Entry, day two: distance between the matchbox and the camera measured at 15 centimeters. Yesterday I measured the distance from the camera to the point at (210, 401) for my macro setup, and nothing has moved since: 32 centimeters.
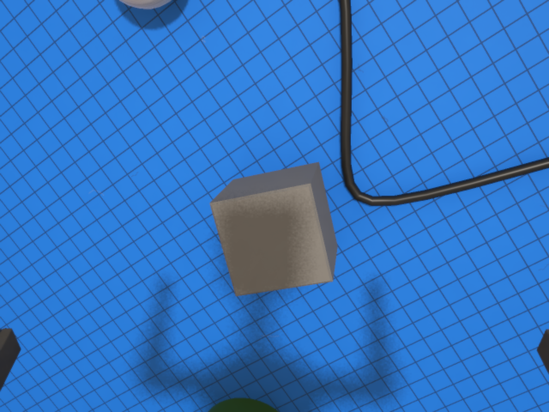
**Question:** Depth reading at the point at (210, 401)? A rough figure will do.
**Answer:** The z-distance from the camera to the point at (210, 401) is 32 centimeters.

